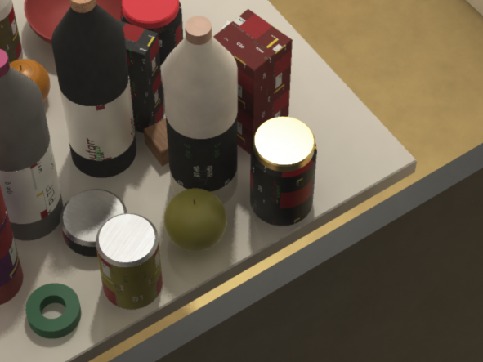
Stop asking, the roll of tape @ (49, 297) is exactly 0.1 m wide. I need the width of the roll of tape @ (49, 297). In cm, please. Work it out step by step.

Actual span = 10.0 cm (from the question)
So the width is 10.0 cm.
